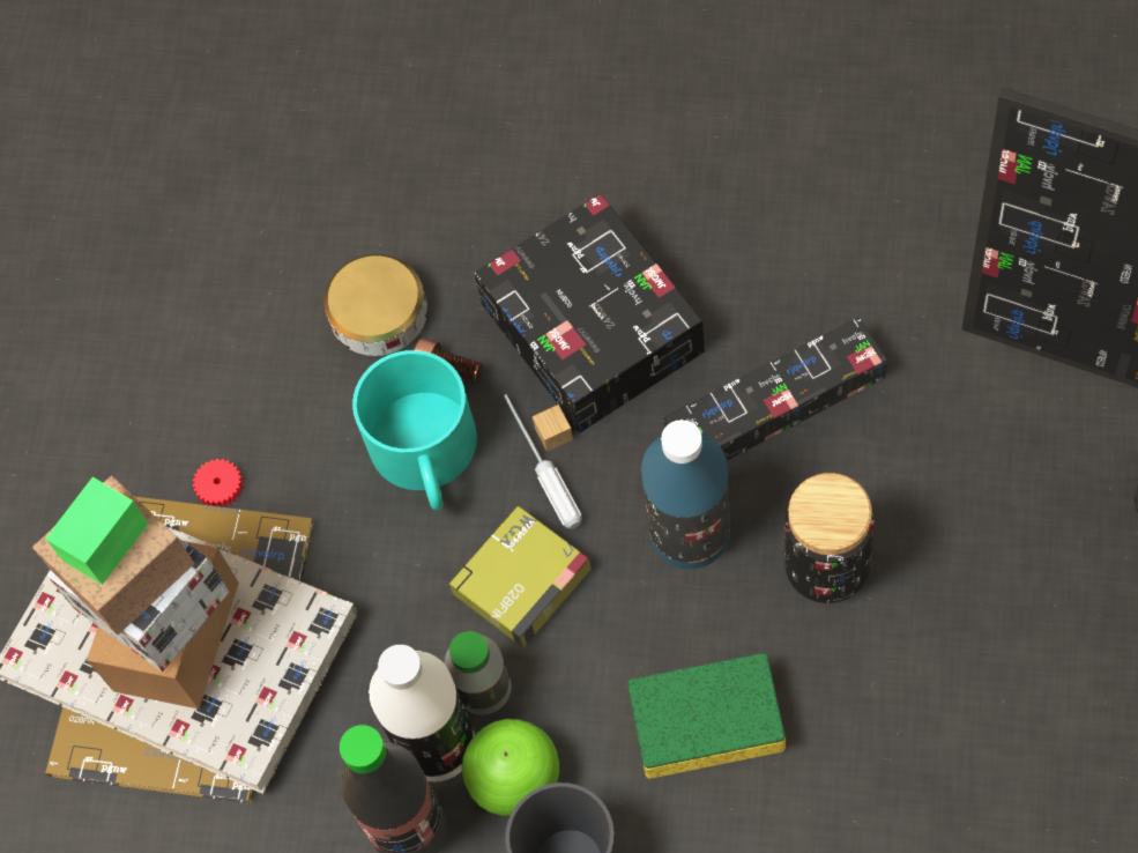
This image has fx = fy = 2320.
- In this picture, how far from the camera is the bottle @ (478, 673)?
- approximately 180 centimeters
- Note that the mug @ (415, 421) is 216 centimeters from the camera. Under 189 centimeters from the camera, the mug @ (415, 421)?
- no
